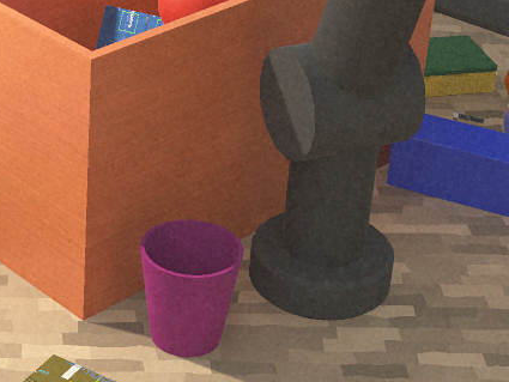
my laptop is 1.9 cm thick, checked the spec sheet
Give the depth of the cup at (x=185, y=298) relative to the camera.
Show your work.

True size ≈ 9.9 cm
Edge pixels: (191, 219), (191, 356)
Size in pixels = 356 - 219 = 137 px
Focal length ≈ 1510 px
Distance = focal length × true size / size in pixels = 1510 × 9.9 / 137 = 109.1 cm
